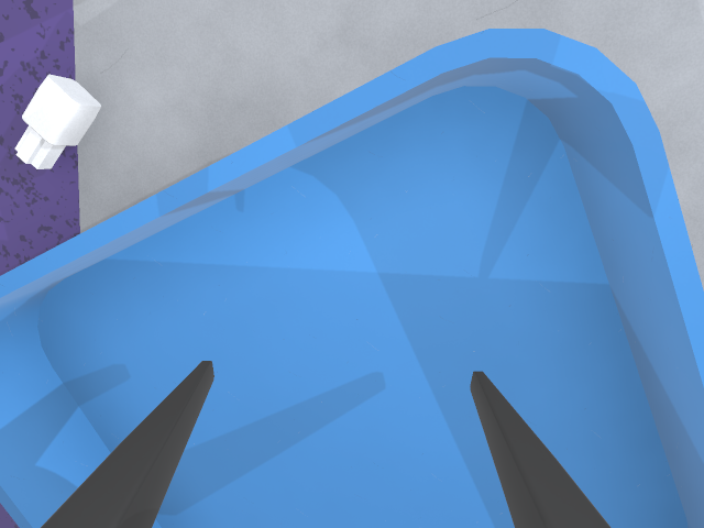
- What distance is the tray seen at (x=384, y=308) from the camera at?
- Approx. 0.167 m
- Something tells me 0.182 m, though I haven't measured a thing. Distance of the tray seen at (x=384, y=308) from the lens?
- Approx. 0.167 m
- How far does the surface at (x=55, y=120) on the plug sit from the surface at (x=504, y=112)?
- Approx. 0.167 m
